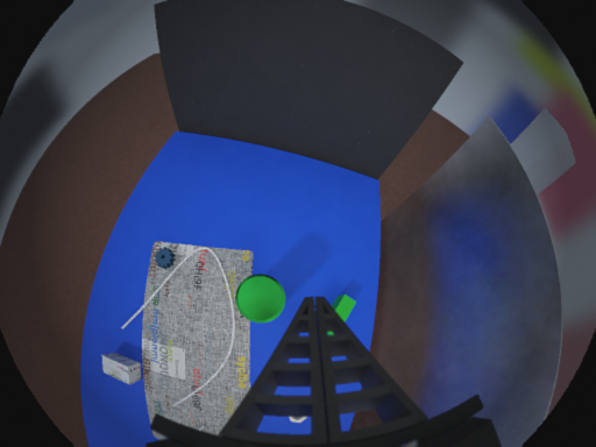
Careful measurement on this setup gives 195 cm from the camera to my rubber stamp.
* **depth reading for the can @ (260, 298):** 23 cm
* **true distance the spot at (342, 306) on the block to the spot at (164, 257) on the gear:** 35 cm
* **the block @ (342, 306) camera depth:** 33 cm
